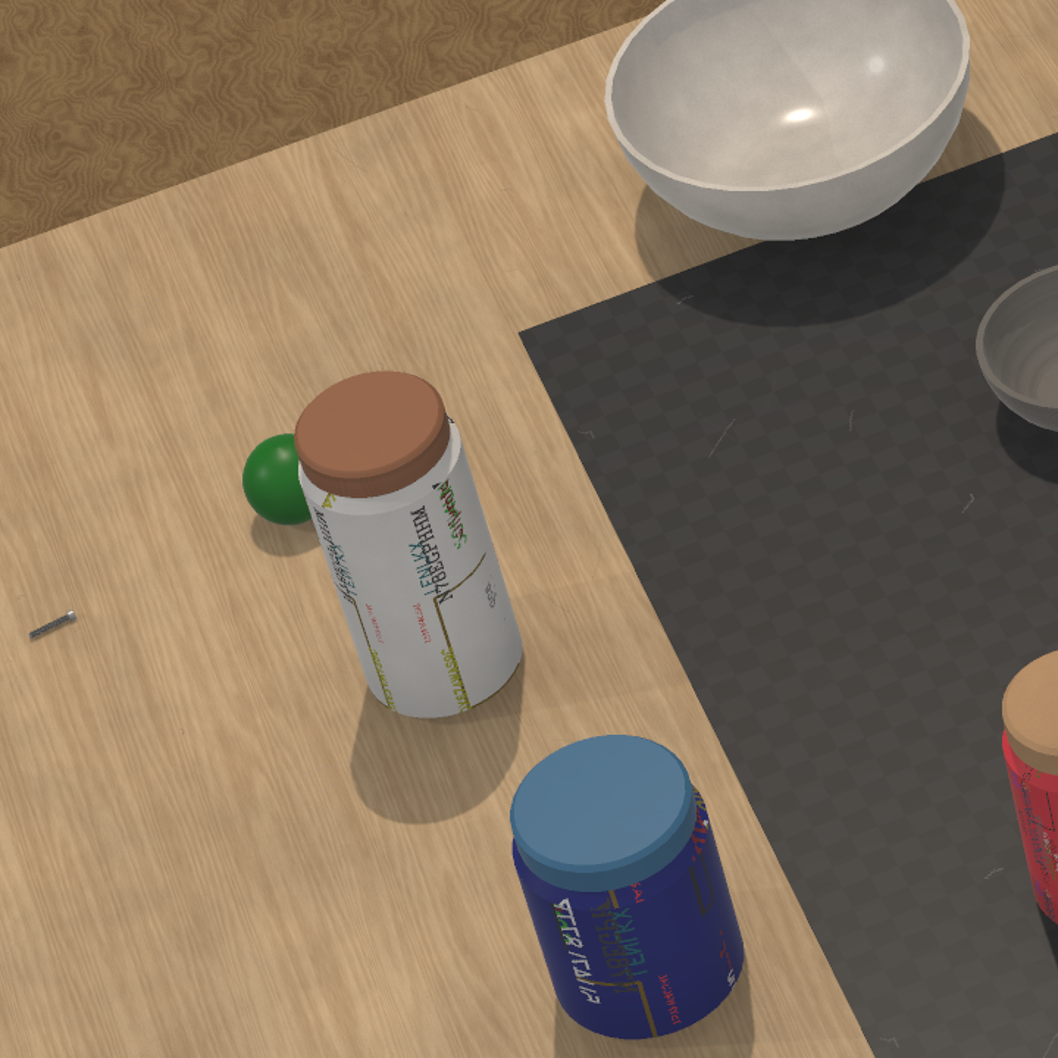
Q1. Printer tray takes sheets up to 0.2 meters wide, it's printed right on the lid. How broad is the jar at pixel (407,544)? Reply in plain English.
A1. I'd put it at 0.07 meters.

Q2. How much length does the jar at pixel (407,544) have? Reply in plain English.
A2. Maybe 0.15 meters.

